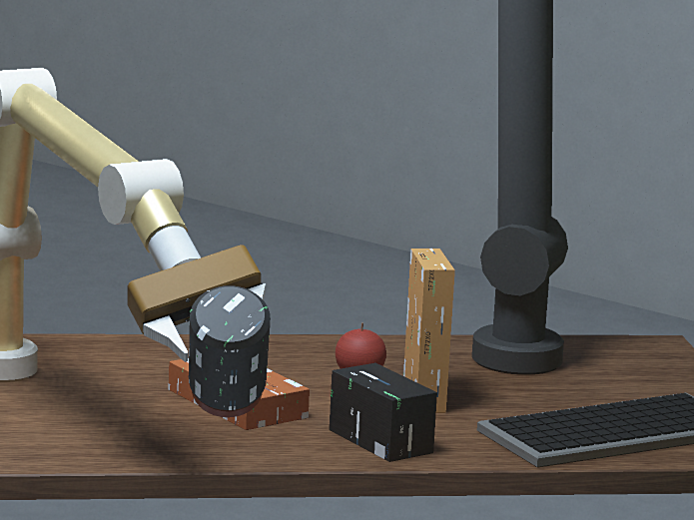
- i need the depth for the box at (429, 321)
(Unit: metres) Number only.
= 2.8
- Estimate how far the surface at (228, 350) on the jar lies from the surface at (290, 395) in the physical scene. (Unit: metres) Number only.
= 0.42
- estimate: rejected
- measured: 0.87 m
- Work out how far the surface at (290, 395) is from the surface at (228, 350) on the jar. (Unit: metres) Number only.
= 0.87
